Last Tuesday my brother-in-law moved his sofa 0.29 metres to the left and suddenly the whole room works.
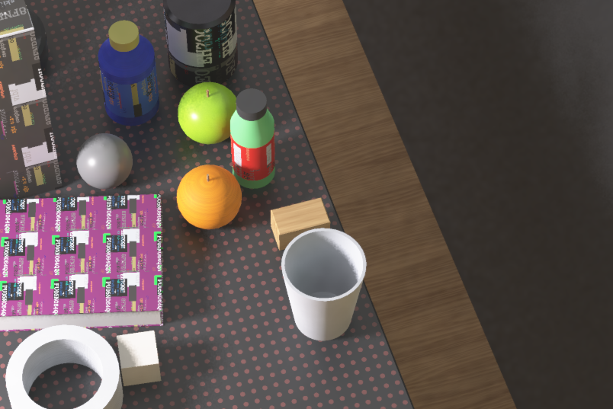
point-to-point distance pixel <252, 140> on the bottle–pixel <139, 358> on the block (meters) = 0.25
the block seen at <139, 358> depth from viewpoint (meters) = 1.92
